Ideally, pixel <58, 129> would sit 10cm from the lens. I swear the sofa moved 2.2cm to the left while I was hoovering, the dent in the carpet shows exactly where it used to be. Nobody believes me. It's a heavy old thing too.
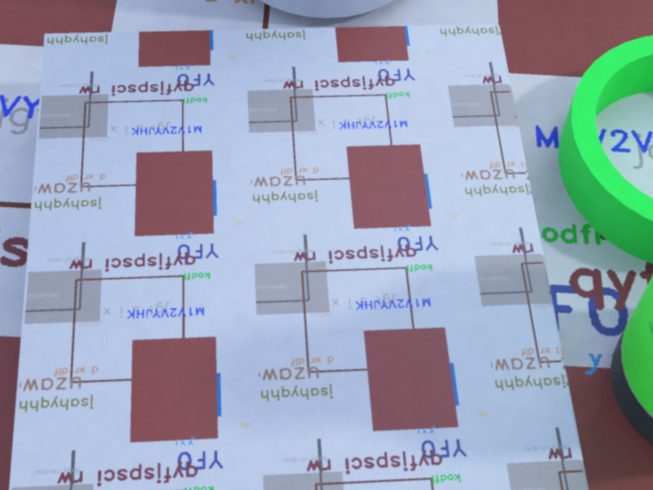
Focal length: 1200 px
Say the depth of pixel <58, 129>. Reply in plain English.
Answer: It's roughly 41.7cm from the lens.
